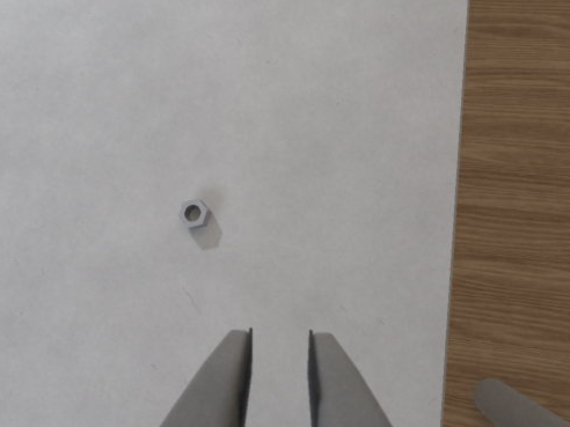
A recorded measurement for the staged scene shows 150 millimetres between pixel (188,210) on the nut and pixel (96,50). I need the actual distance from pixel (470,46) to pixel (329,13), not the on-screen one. 954 millimetres
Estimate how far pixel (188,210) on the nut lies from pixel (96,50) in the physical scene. 150 millimetres
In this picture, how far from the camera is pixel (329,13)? 279 millimetres
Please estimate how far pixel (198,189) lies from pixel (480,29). 1084 millimetres
